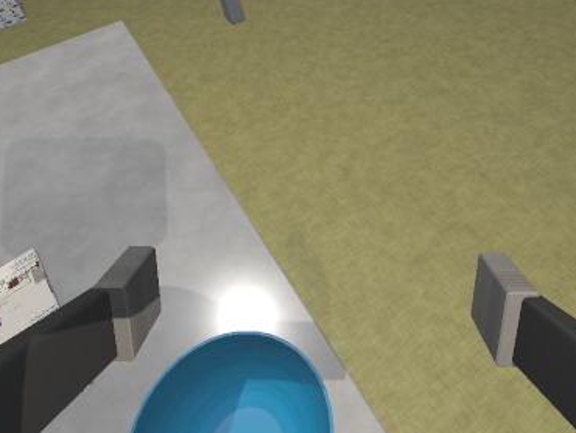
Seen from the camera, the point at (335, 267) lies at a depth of 132.3 centimeters.
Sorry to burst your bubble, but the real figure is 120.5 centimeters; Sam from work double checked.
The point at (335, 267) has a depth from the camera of 120.5 centimeters.
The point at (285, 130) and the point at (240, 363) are 124 centimeters apart.
